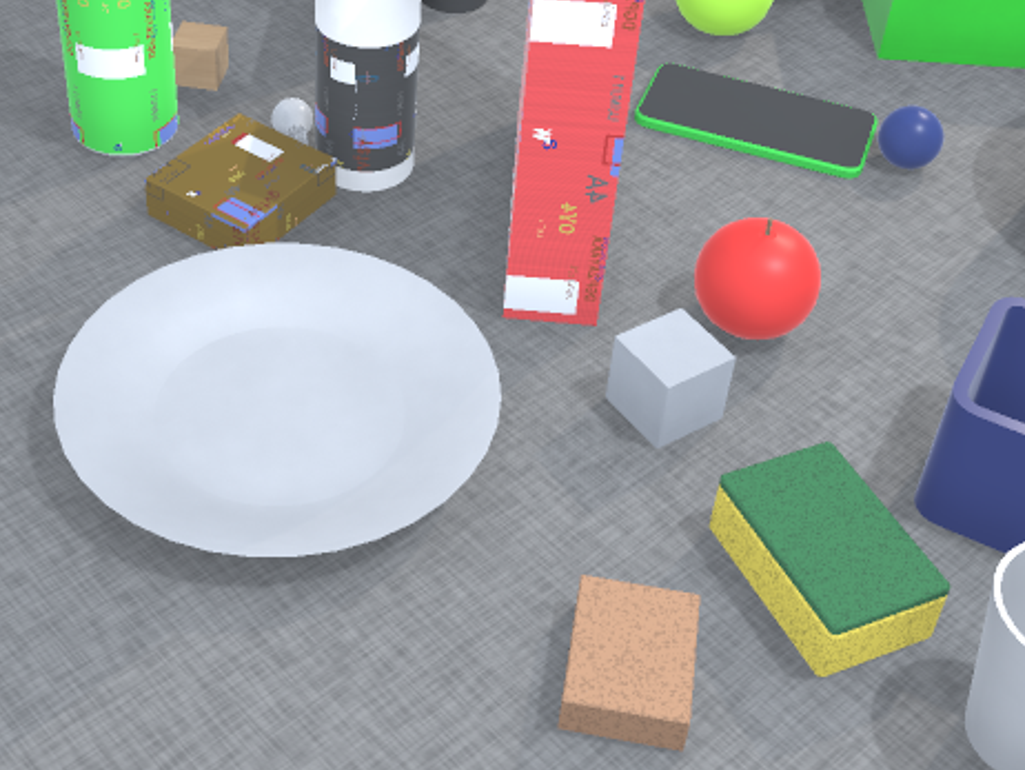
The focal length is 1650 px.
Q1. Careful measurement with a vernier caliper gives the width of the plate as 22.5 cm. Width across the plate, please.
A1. 22.5 cm

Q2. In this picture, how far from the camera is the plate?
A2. 86.2 cm

